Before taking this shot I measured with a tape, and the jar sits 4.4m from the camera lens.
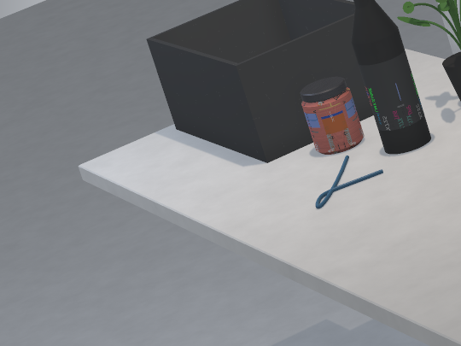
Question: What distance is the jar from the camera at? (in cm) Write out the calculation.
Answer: Depth = 440.0 cm (as stated)
No estimate is needed, so the answer is 440.0 cm.
